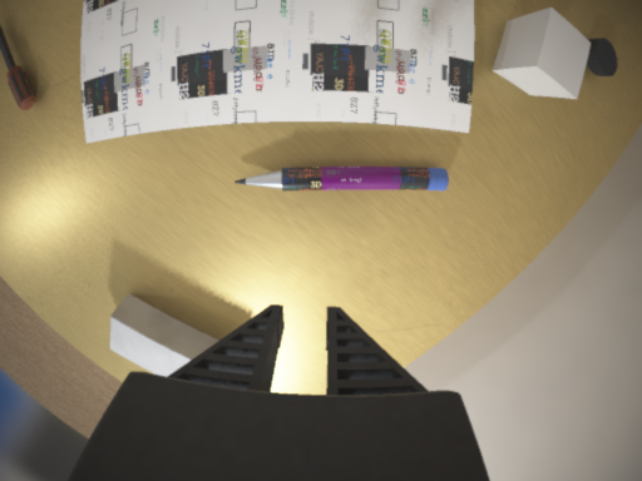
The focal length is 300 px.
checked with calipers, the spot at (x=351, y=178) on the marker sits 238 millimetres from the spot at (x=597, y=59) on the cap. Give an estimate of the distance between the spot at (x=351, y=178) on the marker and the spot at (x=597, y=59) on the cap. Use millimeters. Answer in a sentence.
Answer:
The distance from the spot at (x=351, y=178) on the marker to the spot at (x=597, y=59) on the cap is 238 mm.
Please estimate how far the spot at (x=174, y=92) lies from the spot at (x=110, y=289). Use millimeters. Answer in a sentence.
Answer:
Going straight from the spot at (x=174, y=92) to the spot at (x=110, y=289) covers 215 mm.
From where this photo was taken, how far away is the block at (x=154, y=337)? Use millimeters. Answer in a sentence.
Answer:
The scene depth at the block at (x=154, y=337) is 230 mm.
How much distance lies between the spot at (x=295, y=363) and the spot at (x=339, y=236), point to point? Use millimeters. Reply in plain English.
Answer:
Straight-line distance, the spot at (x=295, y=363) to the spot at (x=339, y=236): 150 mm.
